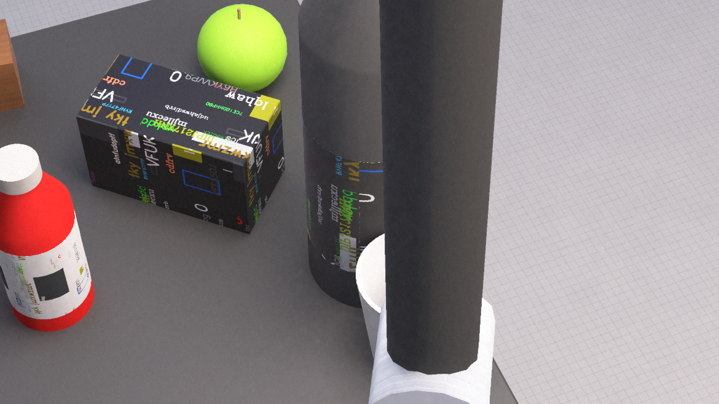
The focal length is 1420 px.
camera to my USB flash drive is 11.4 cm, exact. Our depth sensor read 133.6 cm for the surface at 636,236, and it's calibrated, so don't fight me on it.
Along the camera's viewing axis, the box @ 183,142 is 72.1 cm out.
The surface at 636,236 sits 133.6 cm from the camera.
